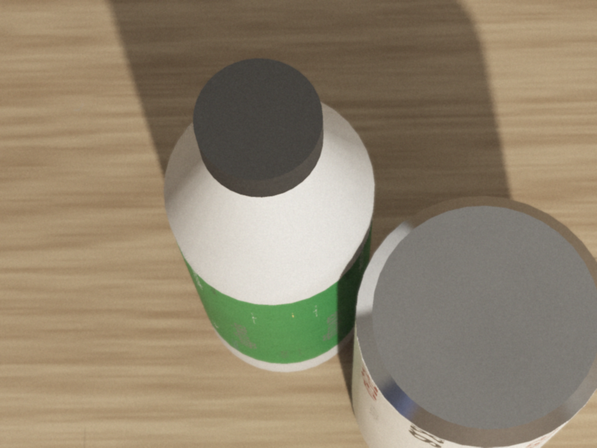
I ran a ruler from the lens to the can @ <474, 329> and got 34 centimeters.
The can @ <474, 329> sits 34 centimeters from the camera.
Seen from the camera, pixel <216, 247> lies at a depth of 34 centimeters.
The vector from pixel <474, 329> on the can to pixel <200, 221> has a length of 7 centimeters.
